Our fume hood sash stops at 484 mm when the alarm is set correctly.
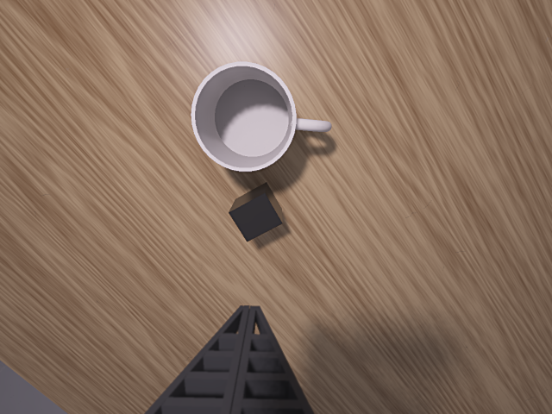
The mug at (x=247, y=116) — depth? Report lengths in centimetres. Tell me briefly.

Seen from the camera, the mug at (x=247, y=116) lies at a depth of 31.9 cm.

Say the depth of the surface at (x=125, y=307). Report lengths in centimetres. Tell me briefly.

Relative to the camera, the surface at (x=125, y=307) sits at a depth of 39.4 cm.

